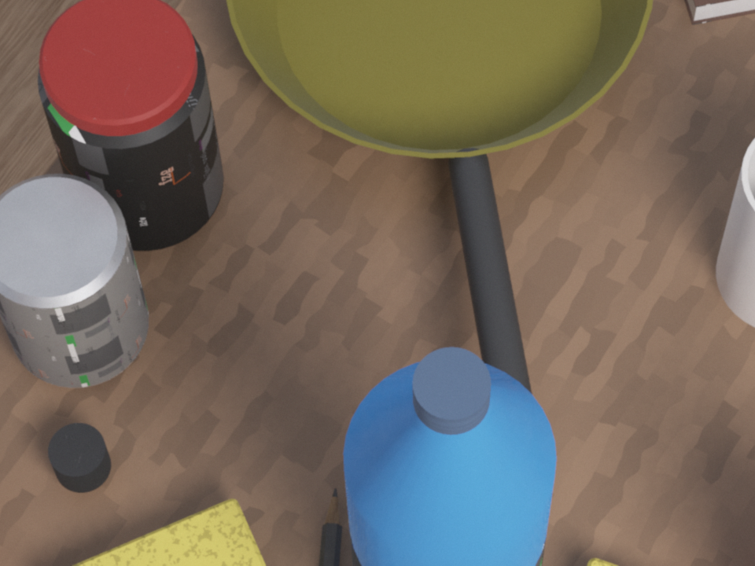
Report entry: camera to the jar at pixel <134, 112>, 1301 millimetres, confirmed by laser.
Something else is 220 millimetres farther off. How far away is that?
1521 millimetres

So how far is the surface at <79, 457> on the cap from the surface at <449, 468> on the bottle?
380 millimetres

